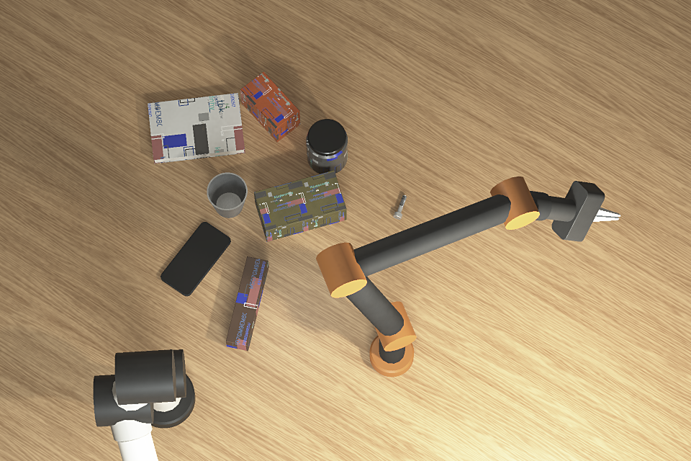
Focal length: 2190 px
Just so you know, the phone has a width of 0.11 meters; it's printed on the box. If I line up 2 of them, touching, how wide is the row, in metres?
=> Going by the figure you gave, it's 0.22 meters.
